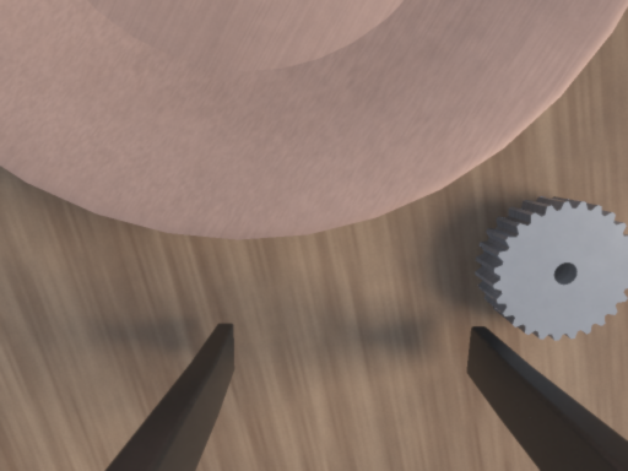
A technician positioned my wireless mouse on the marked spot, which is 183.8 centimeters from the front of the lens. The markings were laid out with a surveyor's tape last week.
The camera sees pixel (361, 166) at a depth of 12.6 centimeters.
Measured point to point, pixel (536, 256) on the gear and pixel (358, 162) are 6.9 centimeters apart.
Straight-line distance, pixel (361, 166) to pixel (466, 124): 3.4 centimeters.
